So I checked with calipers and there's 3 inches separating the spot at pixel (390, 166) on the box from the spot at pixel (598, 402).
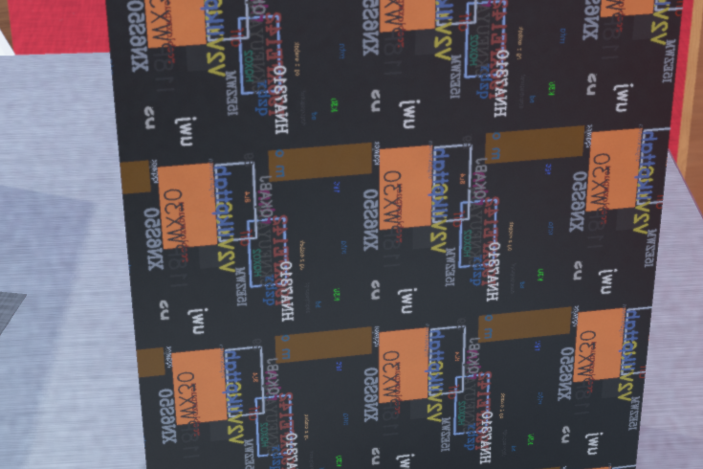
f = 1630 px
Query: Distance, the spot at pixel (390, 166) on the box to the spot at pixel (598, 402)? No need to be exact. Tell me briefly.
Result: It comes to 3 inches.
